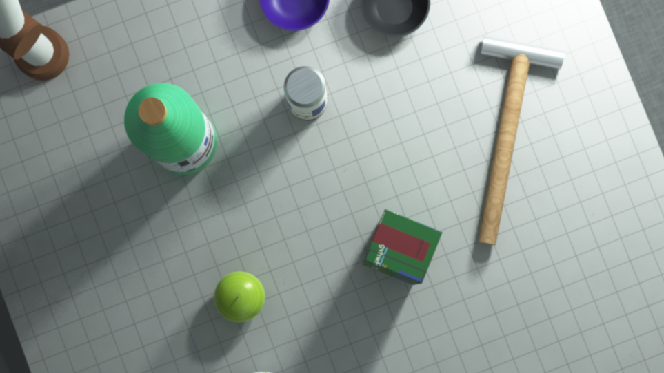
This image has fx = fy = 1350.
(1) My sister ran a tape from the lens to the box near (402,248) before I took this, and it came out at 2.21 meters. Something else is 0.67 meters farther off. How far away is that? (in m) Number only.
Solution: 2.88
